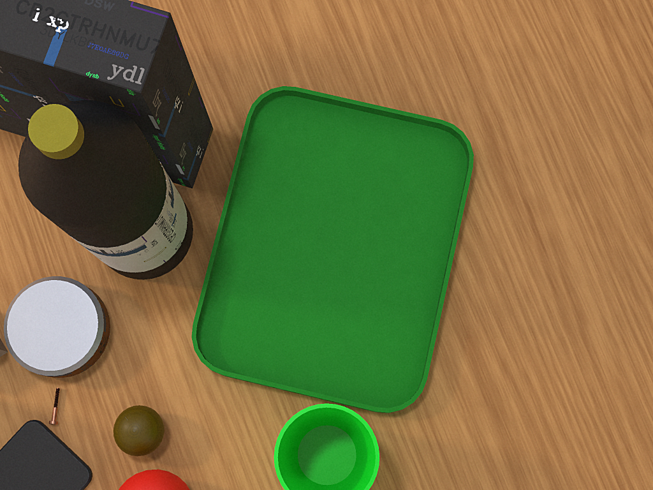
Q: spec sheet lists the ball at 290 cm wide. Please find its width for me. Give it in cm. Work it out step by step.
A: 290 cm can't be right, so I'll go by the picture.
Distance ≈ 86.2 cm
Edges: (113, 430), (164, 430)
Size in the image = 164 - 113 = 51 px
Focal length ≈ 1040 px
Actual size = distance · size in the image / focal length = 86.2 · 51 / 1040 = 4.2 cm
